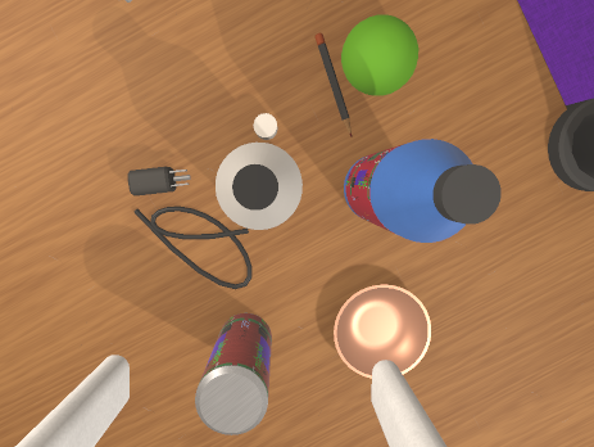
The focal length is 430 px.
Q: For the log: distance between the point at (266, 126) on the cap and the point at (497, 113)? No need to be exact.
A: 23 cm
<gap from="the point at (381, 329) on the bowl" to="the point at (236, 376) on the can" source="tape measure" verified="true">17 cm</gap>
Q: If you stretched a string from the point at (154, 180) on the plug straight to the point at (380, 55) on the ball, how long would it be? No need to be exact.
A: 20 cm
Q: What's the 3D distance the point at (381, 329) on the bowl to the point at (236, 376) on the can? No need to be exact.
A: 17 cm
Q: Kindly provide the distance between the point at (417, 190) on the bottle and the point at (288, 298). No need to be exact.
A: 21 cm
